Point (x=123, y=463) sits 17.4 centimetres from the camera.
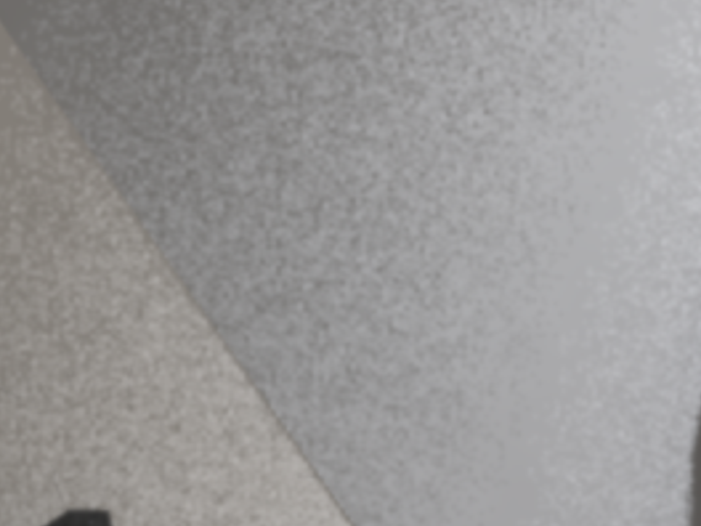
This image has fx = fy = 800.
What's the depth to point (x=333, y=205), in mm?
177mm

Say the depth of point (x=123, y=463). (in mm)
174mm

